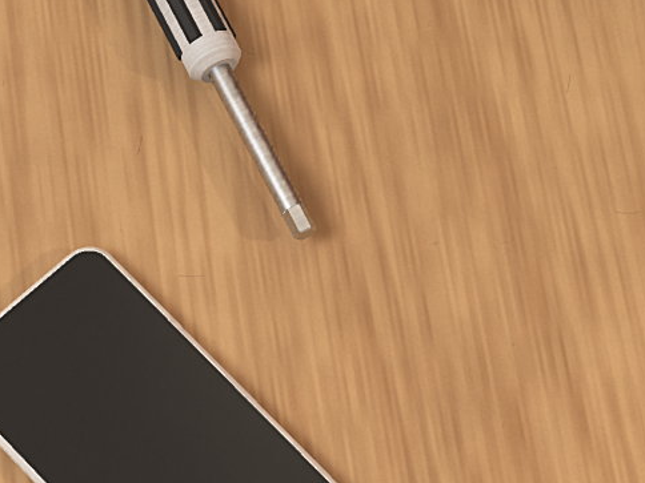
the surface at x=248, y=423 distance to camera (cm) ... 85
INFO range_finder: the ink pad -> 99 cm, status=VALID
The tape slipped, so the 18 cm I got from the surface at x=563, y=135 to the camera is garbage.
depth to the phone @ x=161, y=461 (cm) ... 84
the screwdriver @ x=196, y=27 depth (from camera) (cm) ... 89
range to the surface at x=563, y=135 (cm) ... 89
